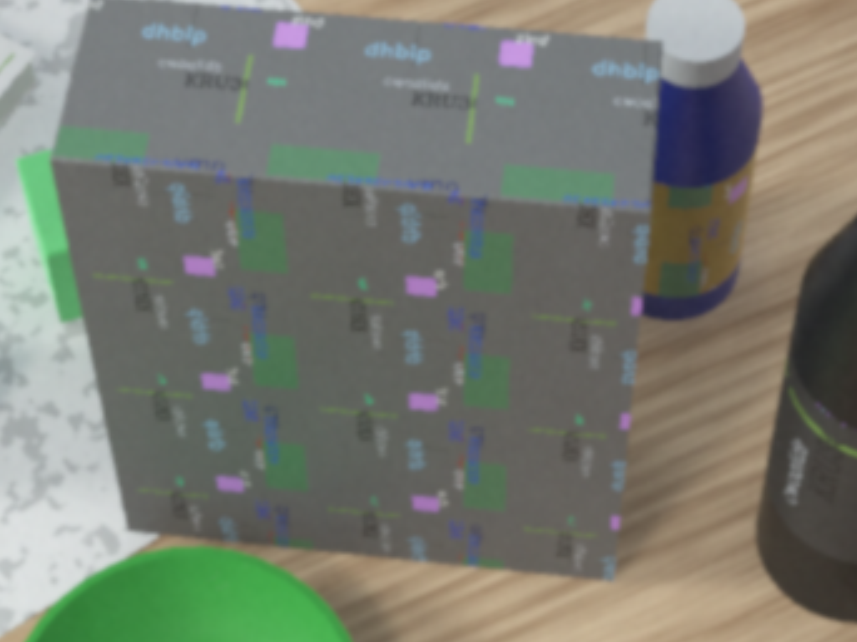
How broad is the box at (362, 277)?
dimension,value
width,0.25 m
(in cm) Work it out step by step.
Actual size = 25.0 cm (given)
No estimate is needed, so the answer is 25.0 cm.
